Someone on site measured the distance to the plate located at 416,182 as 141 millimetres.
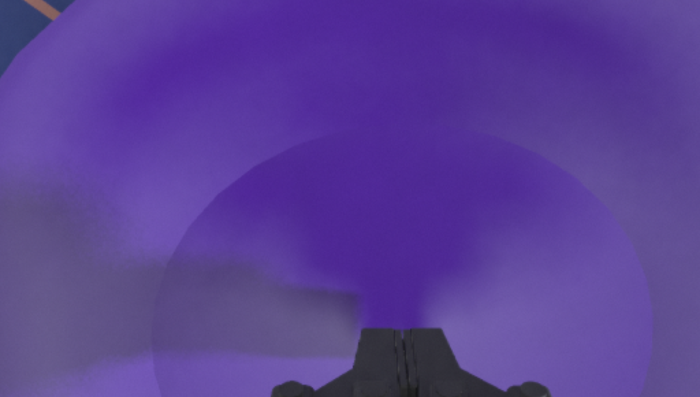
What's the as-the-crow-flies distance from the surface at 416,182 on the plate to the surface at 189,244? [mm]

52 millimetres

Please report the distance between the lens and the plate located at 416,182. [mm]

141 millimetres

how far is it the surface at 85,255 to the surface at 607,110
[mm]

112 millimetres

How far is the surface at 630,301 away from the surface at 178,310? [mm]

105 millimetres

